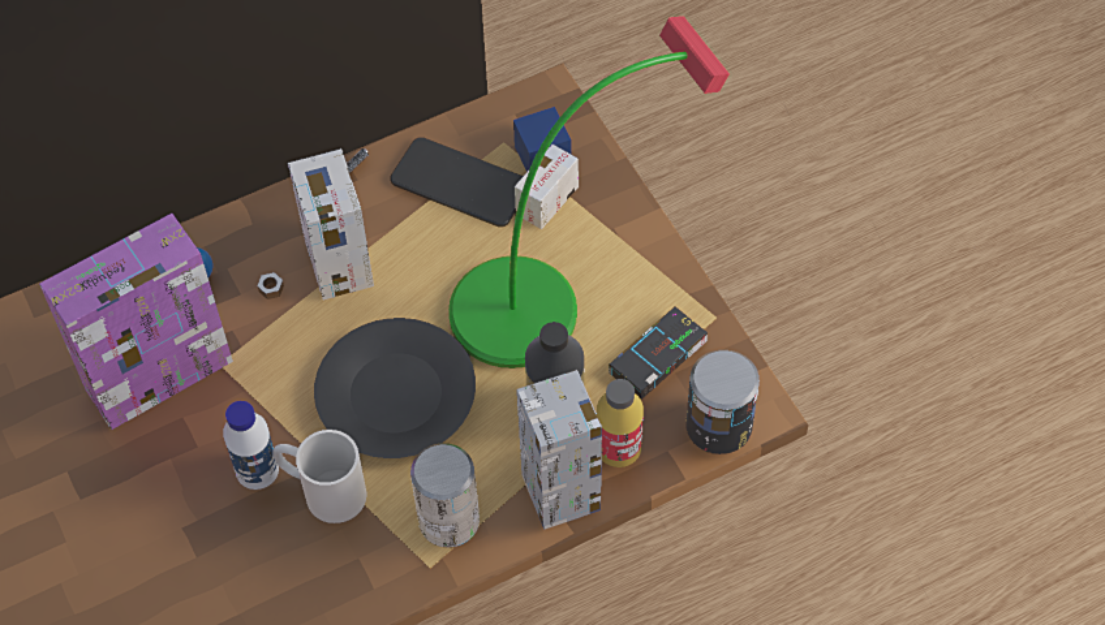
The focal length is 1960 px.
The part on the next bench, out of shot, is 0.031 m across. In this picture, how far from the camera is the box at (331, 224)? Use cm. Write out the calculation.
True span ≈ 6.4 cm
Edge pixels: (304, 231), (360, 217)
Span in pixels = √((360 - 304)² + (231 - 217)²) = 58 px
Depth = focal length × true span / span in pixels = 1960 × 6.4 / 58 = 216.3 cm
